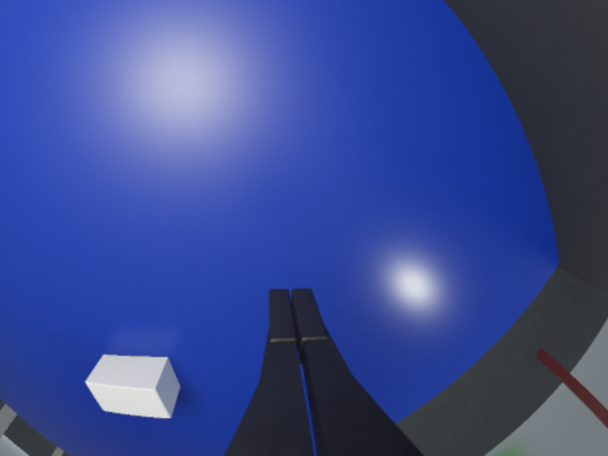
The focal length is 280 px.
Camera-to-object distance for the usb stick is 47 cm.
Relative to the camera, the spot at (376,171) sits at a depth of 23 cm.
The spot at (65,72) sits 16 cm from the camera.
